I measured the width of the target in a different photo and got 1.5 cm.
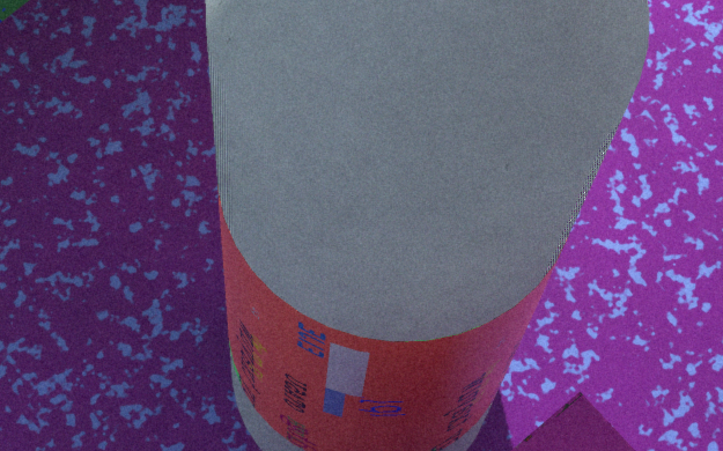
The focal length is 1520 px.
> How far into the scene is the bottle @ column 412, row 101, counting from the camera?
Approx. 27 cm
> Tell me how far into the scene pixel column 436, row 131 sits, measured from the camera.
Approx. 27 cm
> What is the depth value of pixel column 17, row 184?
Approx. 53 cm
